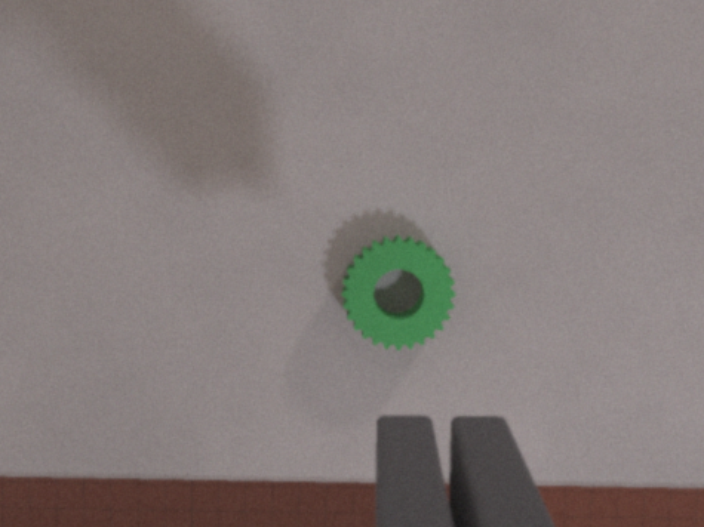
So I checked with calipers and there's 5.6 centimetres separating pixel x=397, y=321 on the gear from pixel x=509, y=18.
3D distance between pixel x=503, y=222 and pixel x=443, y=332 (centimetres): 2.2
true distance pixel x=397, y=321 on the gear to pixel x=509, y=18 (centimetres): 5.6
